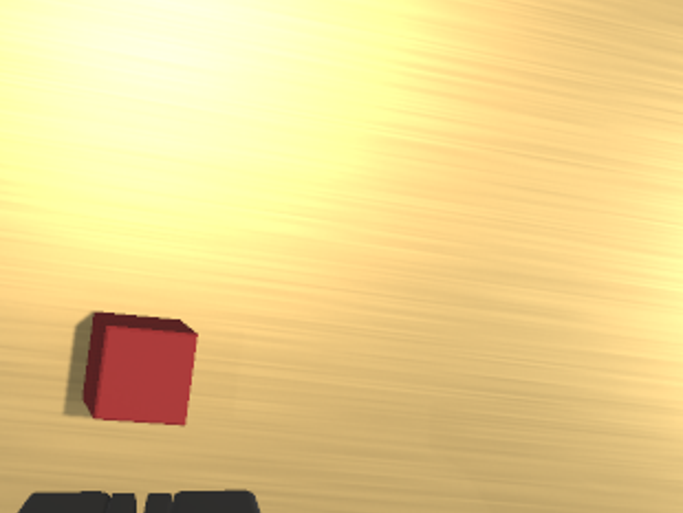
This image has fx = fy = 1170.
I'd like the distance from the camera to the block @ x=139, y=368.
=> approx. 211 millimeters
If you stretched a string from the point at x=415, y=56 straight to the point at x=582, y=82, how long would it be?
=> approx. 39 millimeters
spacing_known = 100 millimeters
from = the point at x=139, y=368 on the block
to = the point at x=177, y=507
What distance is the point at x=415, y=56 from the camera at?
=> approx. 235 millimeters
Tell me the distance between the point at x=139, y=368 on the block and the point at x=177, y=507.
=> 100 millimeters
